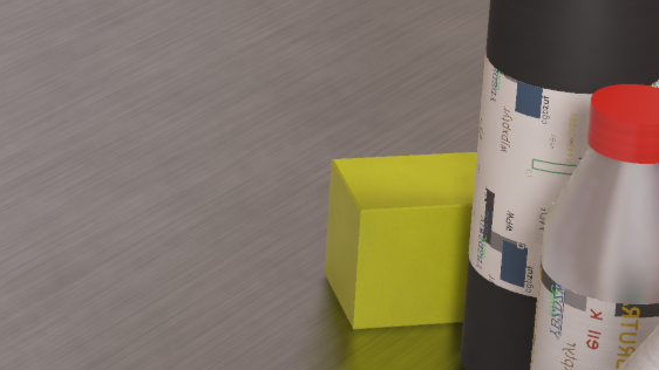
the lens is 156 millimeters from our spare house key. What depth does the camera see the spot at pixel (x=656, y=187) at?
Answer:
About 821 millimeters.
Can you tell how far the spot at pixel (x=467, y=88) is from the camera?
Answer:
About 1177 millimeters.
